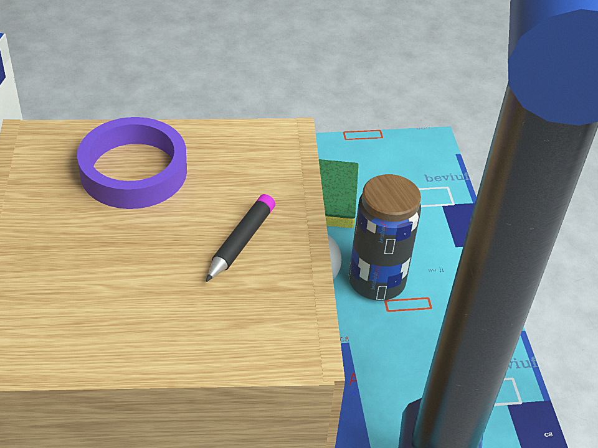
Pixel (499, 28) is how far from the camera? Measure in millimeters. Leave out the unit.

2662

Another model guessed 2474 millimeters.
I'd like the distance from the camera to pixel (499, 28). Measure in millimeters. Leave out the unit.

2662

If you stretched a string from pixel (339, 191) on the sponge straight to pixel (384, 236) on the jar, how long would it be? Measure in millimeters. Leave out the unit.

196

